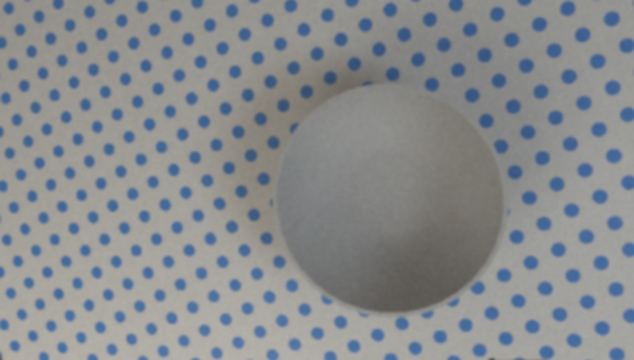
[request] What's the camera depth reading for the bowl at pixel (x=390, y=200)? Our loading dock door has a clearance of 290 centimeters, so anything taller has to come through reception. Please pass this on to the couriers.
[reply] 39.8 centimeters.
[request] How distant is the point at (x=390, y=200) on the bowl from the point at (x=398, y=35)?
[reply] 11.8 centimeters.
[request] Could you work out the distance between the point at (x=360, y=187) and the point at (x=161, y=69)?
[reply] 18 centimeters.
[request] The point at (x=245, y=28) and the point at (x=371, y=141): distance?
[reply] 12.8 centimeters.
